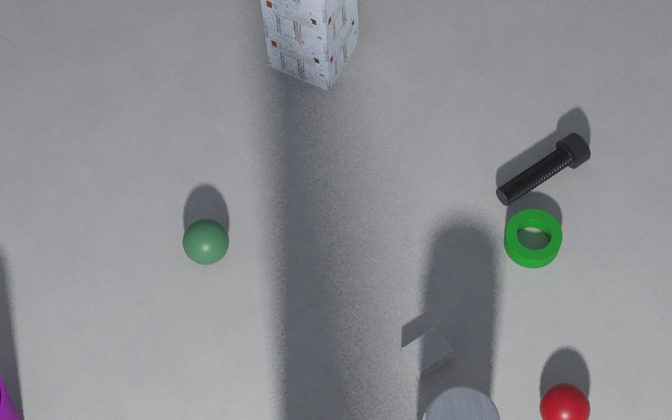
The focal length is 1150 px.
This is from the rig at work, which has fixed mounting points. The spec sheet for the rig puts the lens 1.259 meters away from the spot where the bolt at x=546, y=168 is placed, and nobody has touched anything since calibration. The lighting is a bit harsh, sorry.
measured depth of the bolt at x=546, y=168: 1.259 meters
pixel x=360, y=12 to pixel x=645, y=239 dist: 0.431 meters
